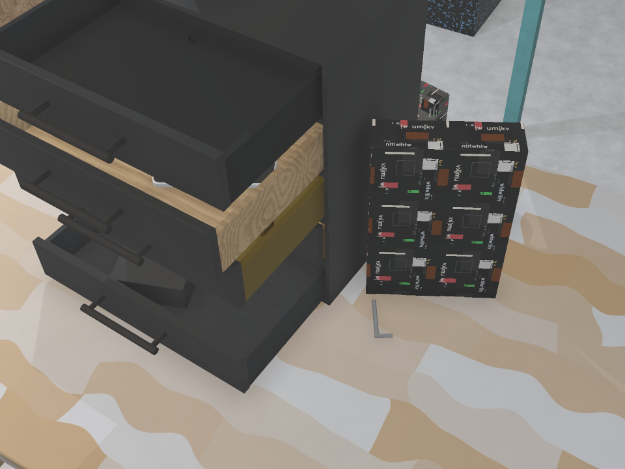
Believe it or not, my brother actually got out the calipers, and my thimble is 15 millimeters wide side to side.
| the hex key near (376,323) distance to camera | 1173 millimeters |
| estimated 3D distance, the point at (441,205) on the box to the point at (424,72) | 2146 millimeters |
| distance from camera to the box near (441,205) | 1073 millimeters |
